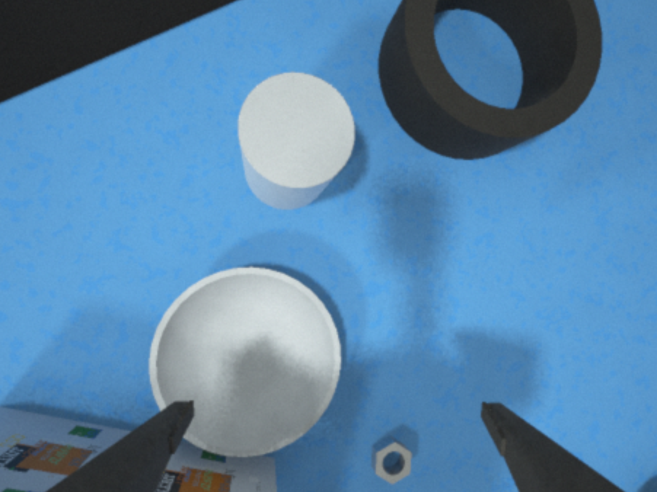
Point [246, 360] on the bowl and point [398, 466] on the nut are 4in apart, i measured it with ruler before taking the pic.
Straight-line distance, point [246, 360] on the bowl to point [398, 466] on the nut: 4in.
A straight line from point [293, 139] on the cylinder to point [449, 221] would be 4.8in long.
